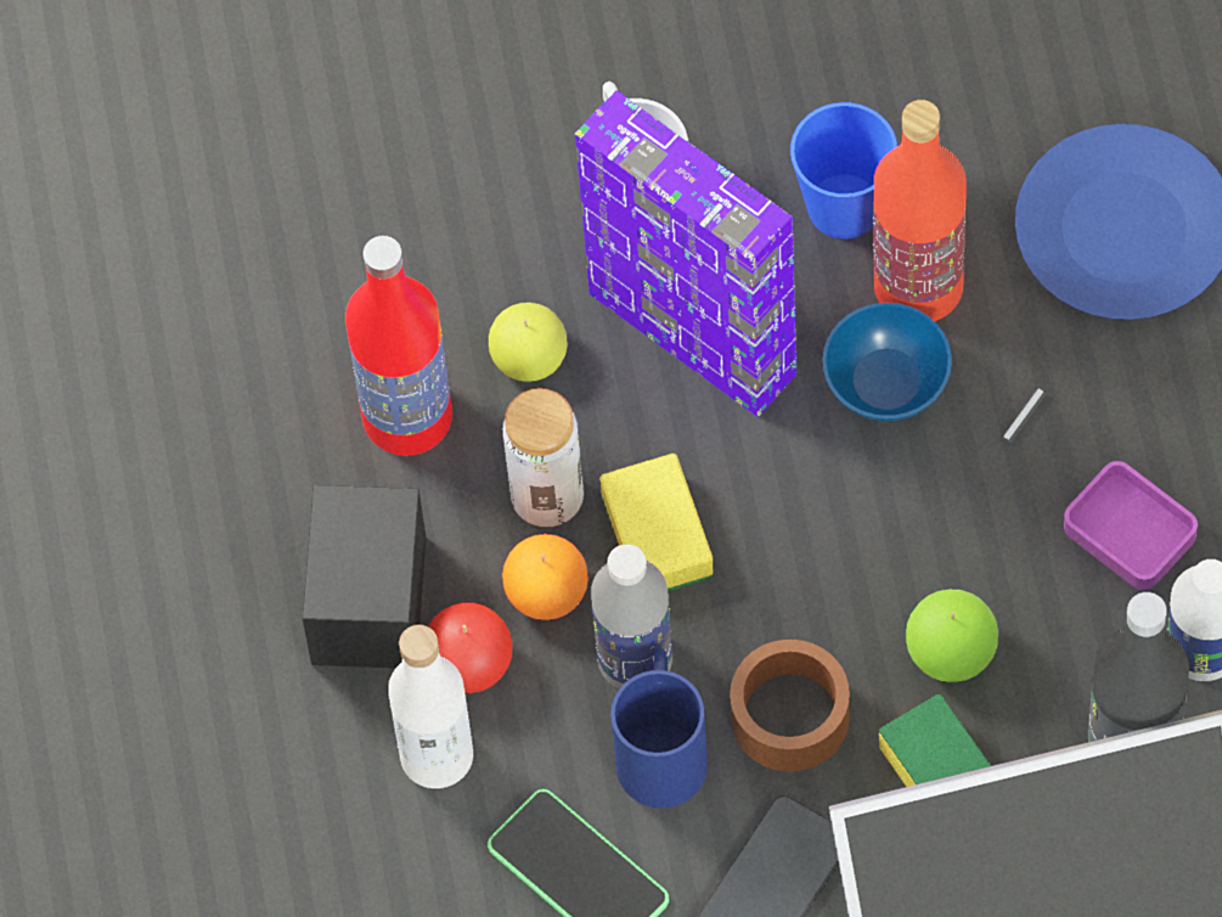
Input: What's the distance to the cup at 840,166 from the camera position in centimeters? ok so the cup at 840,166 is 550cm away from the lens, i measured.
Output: 550cm
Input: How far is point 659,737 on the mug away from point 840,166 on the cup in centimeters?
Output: approximately 54cm
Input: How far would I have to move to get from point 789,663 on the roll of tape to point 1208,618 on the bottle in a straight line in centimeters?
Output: approximately 35cm
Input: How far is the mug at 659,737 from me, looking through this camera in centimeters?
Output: approximately 529cm
